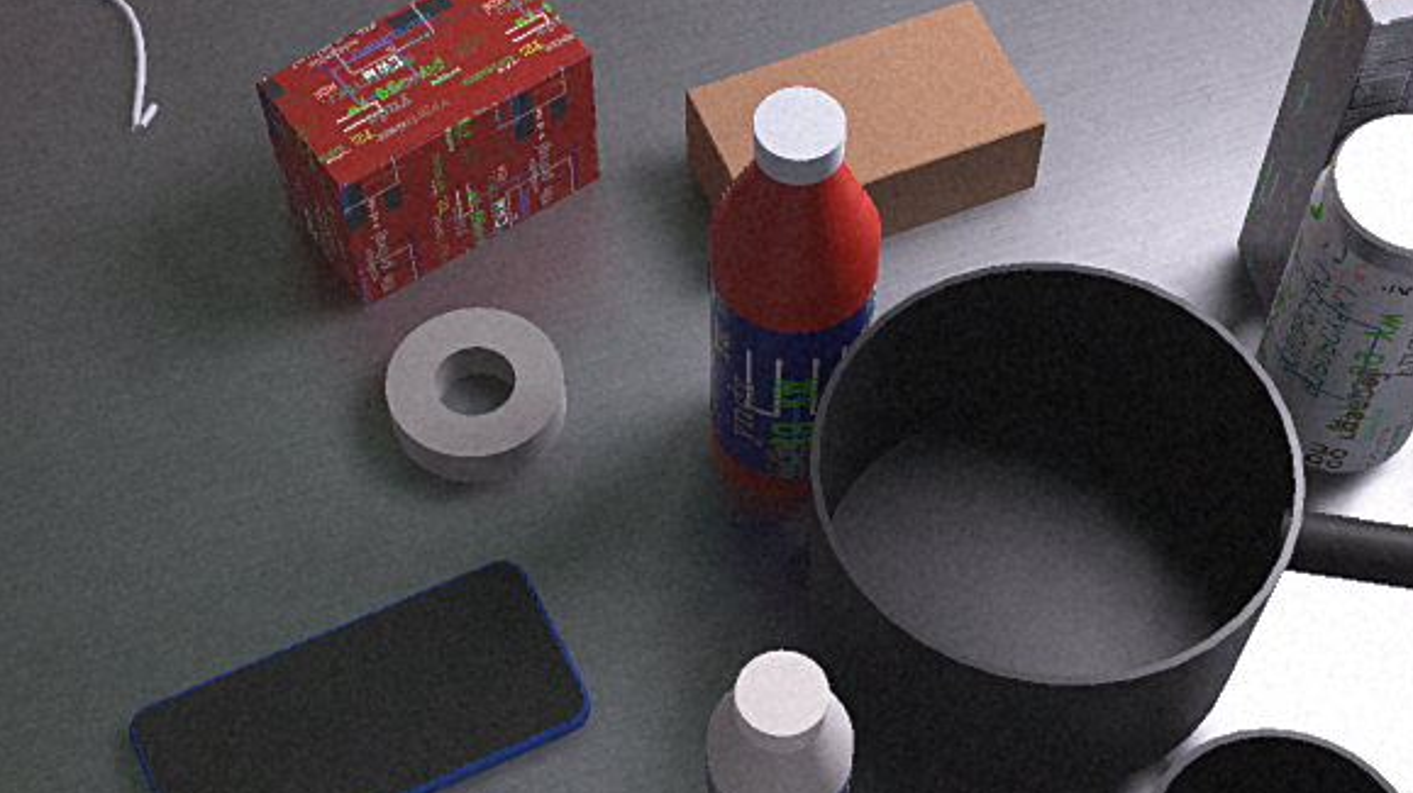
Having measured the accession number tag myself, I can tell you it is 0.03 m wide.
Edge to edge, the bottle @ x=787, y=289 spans 0.057 m.
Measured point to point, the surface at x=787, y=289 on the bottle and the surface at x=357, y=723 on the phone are 0.225 m apart.
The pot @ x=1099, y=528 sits 0.913 m from the camera.
